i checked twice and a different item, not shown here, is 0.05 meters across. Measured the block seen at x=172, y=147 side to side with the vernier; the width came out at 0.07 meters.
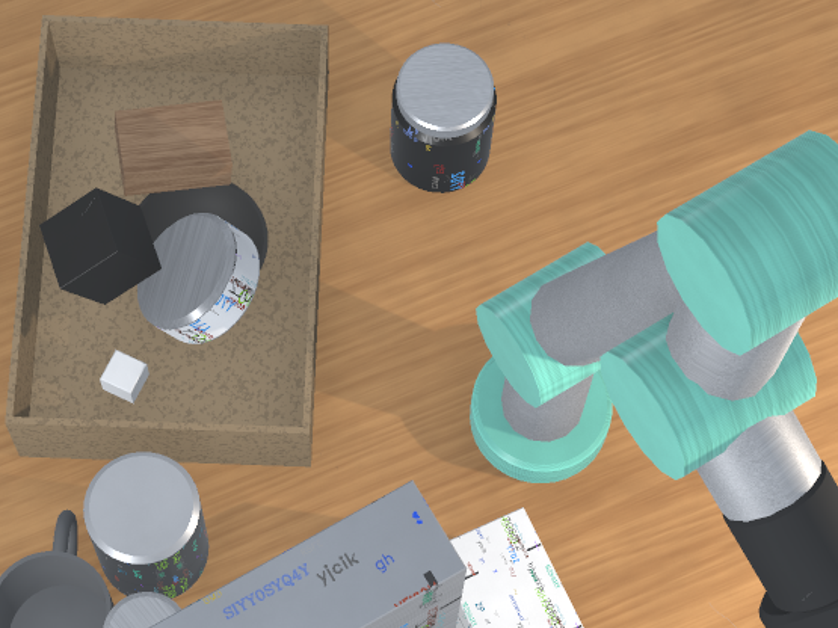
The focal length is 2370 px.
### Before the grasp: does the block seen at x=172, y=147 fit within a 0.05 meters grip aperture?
nope

